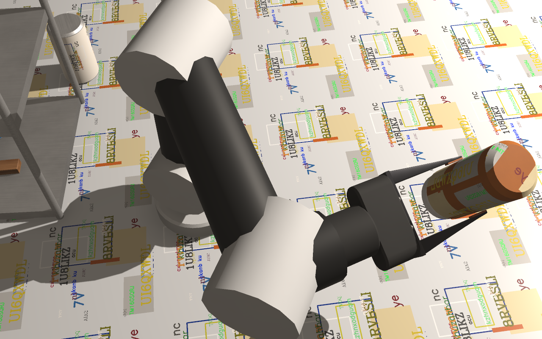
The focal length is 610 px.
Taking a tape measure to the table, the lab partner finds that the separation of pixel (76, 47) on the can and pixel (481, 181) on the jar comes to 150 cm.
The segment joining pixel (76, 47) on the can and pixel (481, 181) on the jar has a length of 150 cm.
